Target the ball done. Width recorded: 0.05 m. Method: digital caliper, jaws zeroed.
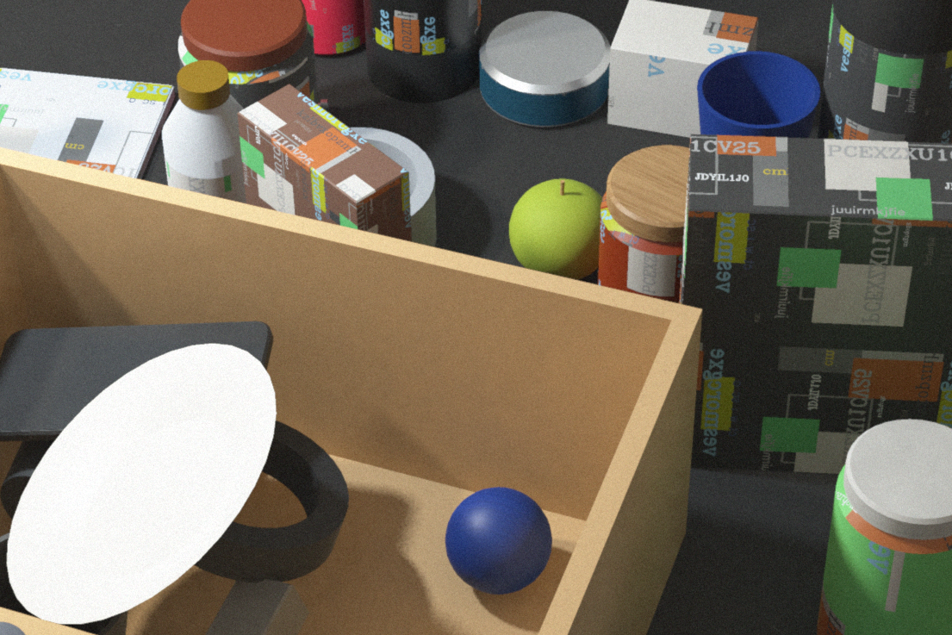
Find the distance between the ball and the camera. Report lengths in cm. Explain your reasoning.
Real size = 5.0 cm (given)
Opposite edges: (461, 502), (536, 578)
Apparent size = √((536 - 461)² + (578 - 502)²) = 107 px
Focal length ≈ 2510 px
Distance from the camera = focal length · real size / apparent size = 2510 · 5.0 / 107 = 117.3 cm
